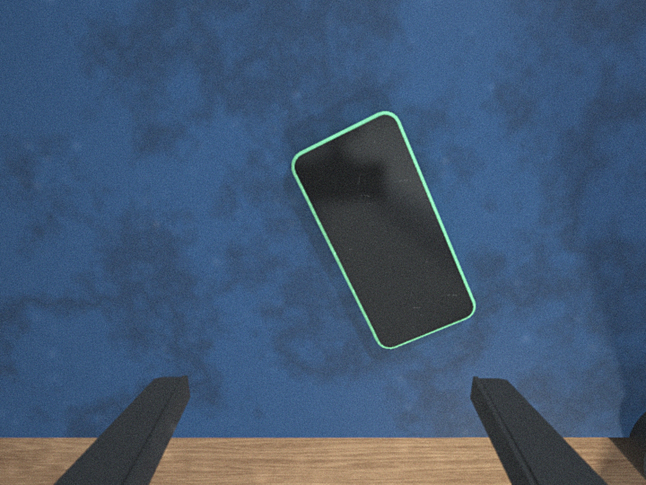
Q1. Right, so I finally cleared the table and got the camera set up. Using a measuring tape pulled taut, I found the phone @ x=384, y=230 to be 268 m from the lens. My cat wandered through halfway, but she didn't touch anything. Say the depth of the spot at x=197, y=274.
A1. around 290 mm

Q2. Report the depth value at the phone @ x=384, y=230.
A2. That 268 m doesn't fit this picture. I'd estimate 268 mm.

